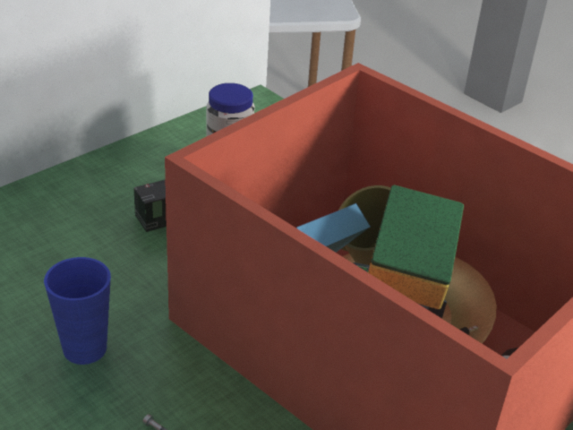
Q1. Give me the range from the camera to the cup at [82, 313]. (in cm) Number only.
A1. 92

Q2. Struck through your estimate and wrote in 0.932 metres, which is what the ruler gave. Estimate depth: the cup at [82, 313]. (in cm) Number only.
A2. 93.2

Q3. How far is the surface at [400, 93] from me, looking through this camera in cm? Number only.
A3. 105.5

